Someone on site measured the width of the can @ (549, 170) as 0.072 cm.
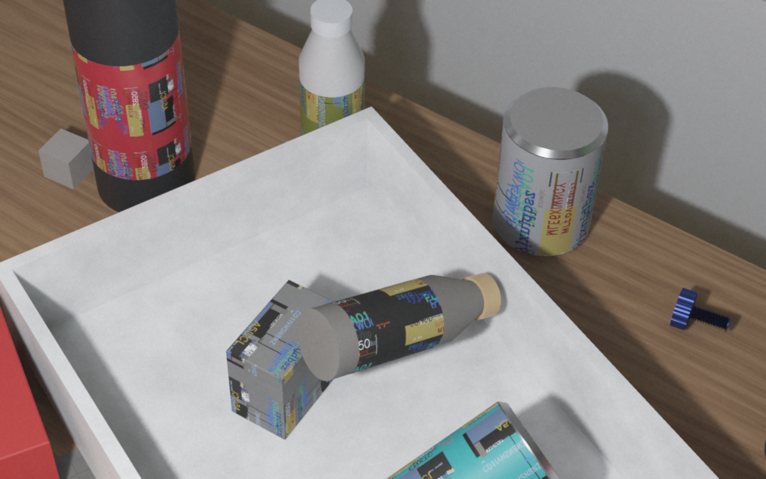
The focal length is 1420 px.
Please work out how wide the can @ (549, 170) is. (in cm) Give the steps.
0.072 cm can't be right, so I'll go by the picture.
Distance from the camera: about 101.8 cm
Edge pixels: (498, 164), (598, 179)
Apparent span = sqrt((598 - 498)^2 + (179 - 164)^2) = 101 px
Actual span = distance from the camera * apparent span / focal length = 101.8 * 101 / 1420 = 7.2 cm
